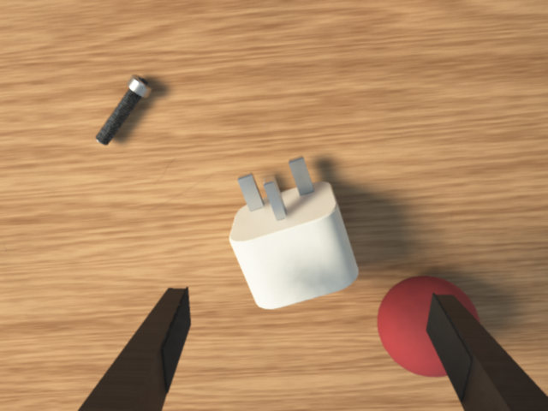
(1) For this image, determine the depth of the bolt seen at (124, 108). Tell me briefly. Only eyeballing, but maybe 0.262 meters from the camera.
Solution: Around 0.168 meters.
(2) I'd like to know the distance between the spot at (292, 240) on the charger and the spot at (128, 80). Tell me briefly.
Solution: ~0.09 meters
